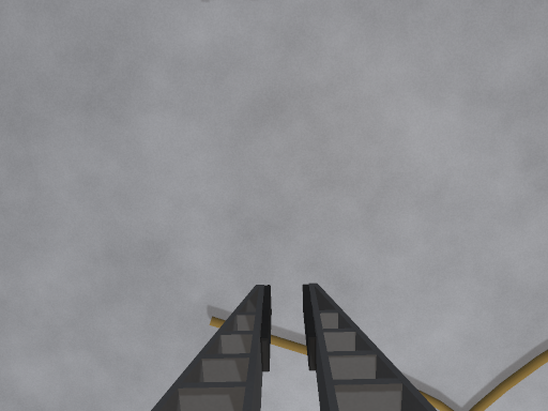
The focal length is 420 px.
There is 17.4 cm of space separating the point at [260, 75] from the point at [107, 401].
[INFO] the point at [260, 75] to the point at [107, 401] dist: 17.4 cm
